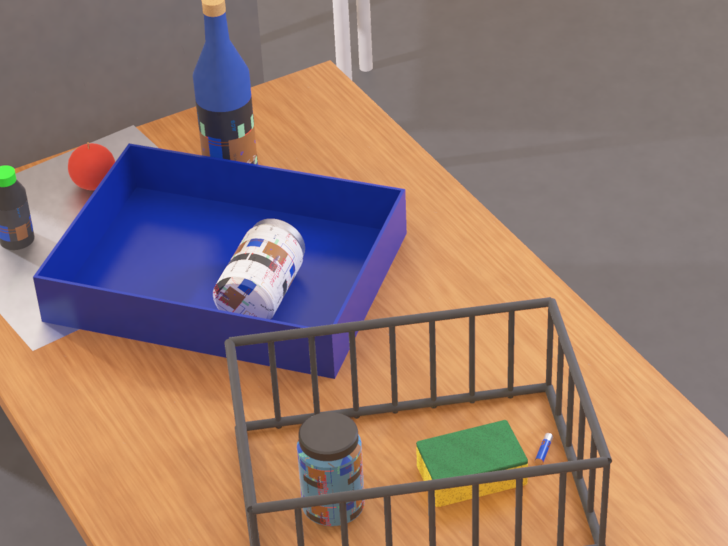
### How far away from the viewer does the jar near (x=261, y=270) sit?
2.32m.

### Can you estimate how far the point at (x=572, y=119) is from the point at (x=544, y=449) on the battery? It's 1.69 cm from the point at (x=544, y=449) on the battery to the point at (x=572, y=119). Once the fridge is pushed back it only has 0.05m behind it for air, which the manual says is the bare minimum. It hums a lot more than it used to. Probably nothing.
It looks closer to 1.69m, so I'd double-check that 1.69 cm.

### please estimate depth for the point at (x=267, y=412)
2.24m.

